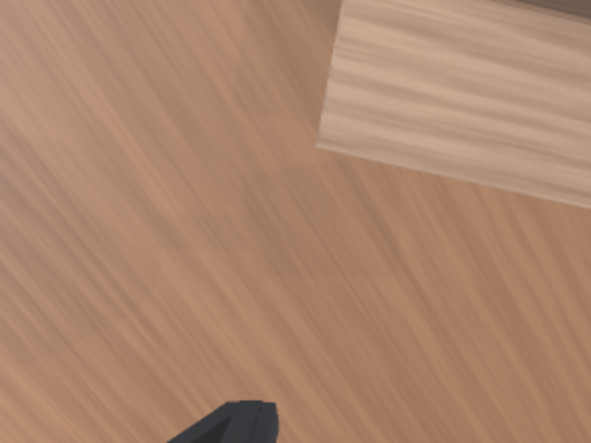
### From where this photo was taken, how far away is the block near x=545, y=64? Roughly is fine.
about 10 inches

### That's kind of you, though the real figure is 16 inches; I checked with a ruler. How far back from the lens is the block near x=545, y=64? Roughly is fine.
16 inches

